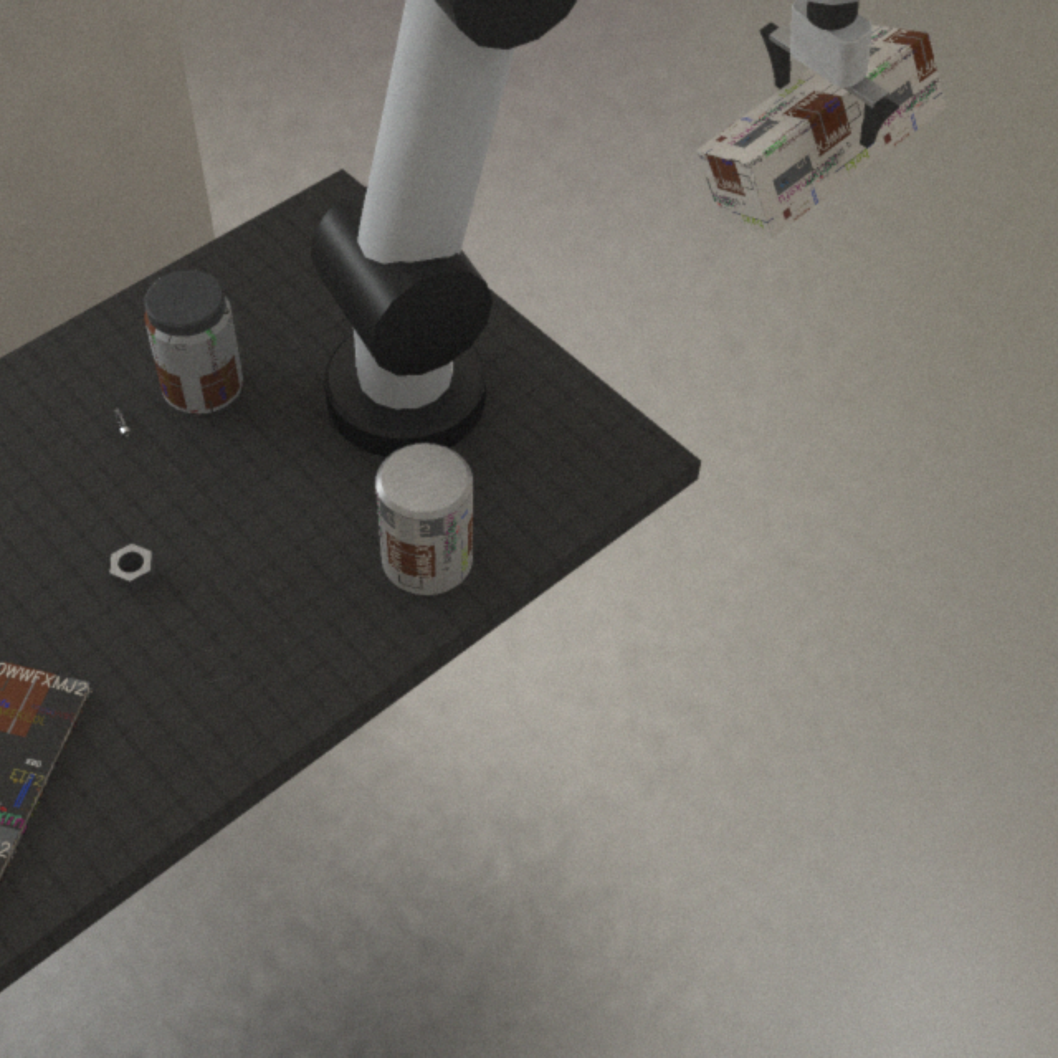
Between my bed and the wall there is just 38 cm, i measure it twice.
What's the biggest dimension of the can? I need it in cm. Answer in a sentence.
It's about 12 cm long.
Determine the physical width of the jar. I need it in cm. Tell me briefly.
The jar: about 7 cm.
